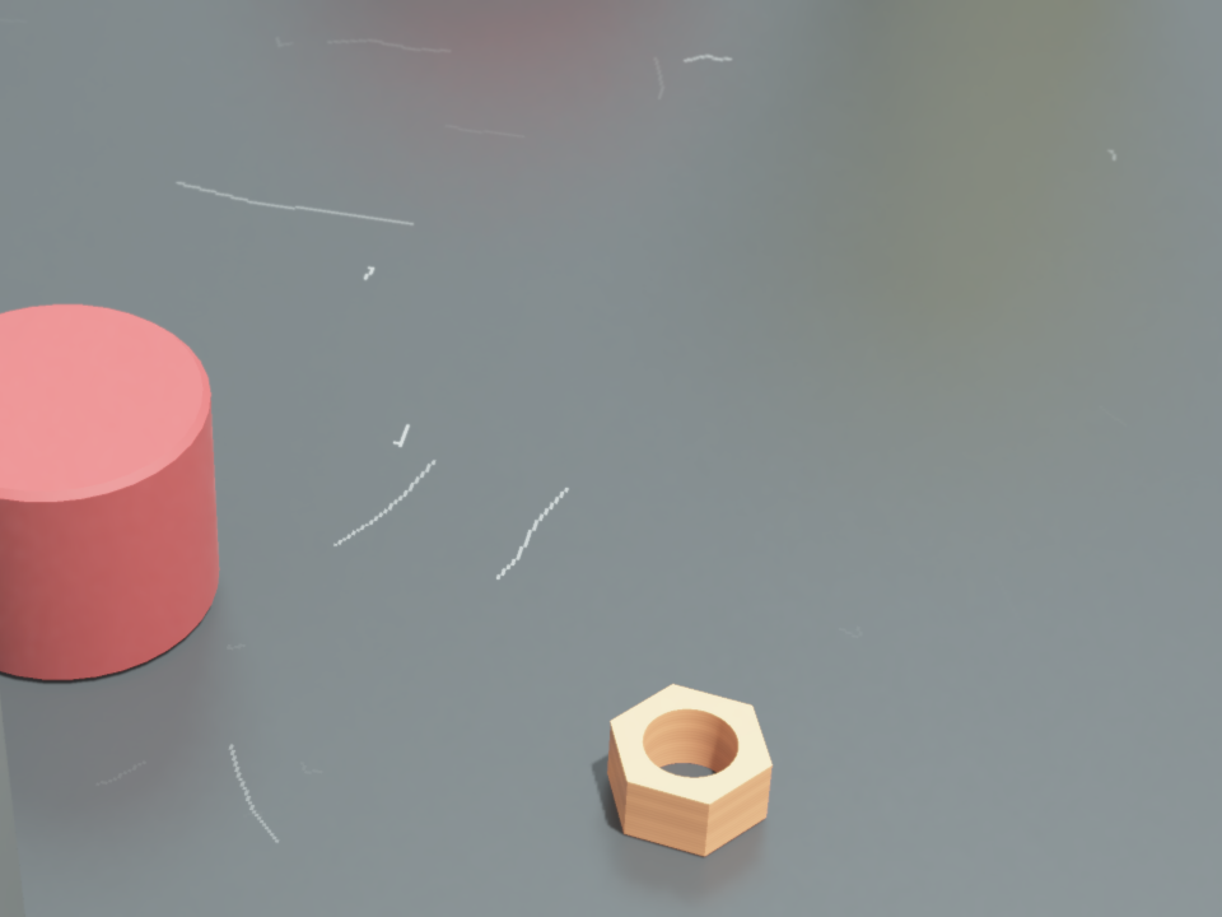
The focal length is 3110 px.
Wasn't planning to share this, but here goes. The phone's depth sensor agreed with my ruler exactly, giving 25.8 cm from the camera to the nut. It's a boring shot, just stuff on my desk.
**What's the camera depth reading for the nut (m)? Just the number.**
0.258

